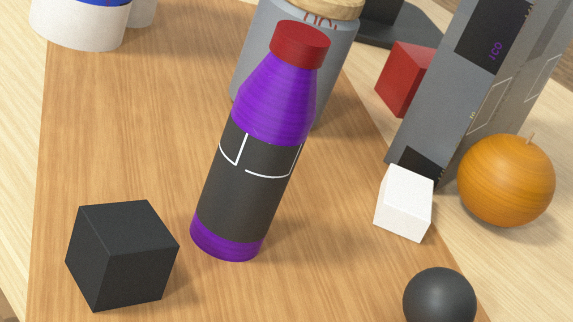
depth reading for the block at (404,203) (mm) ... 538
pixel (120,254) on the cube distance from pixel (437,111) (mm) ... 308
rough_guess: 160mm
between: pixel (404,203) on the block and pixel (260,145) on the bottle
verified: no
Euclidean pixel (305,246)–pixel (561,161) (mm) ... 382
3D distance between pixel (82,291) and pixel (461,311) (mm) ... 205
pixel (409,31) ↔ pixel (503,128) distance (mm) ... 261
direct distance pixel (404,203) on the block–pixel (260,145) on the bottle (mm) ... 164
